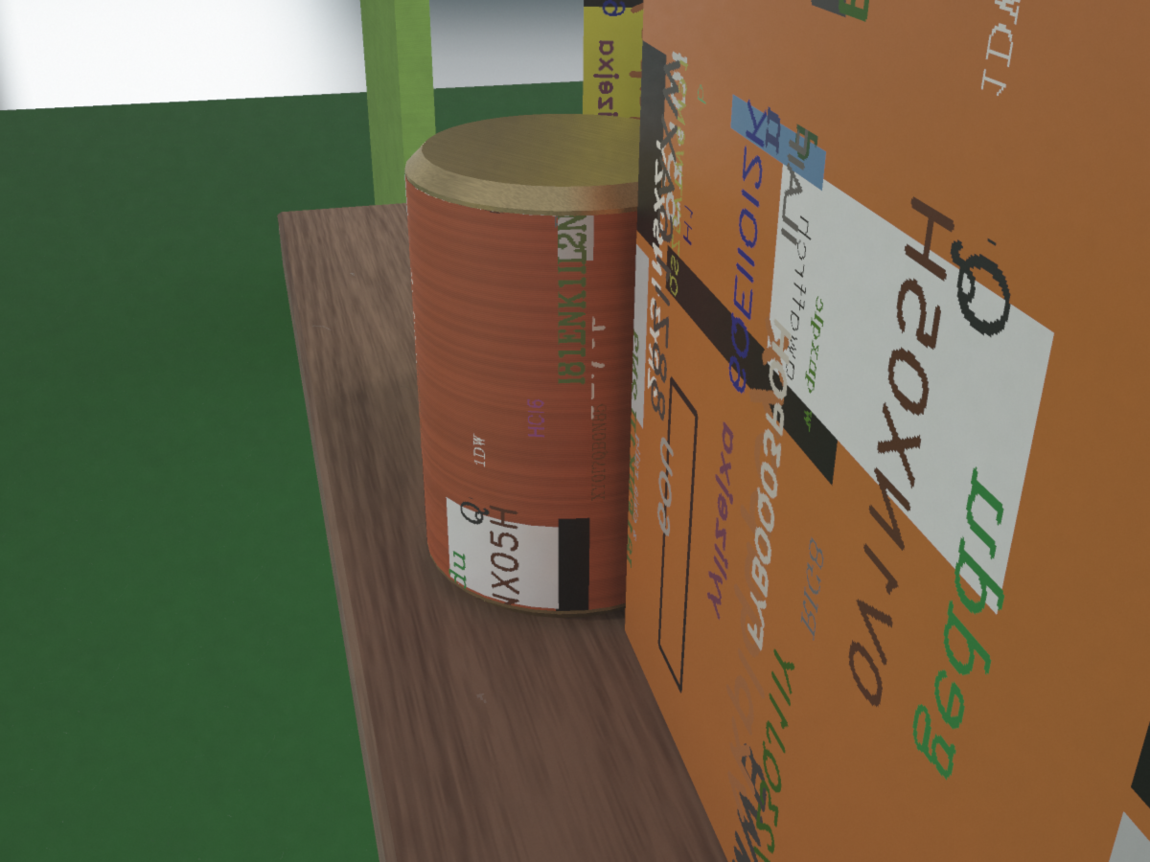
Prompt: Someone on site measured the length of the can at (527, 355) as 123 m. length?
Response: It looks closer to 123 millimeters, so I'd double-check that 123 m.

